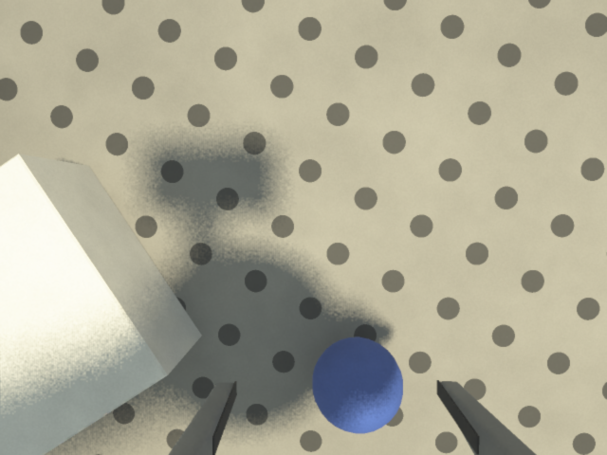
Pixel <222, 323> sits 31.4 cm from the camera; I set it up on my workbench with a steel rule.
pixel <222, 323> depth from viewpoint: 31.4 cm.
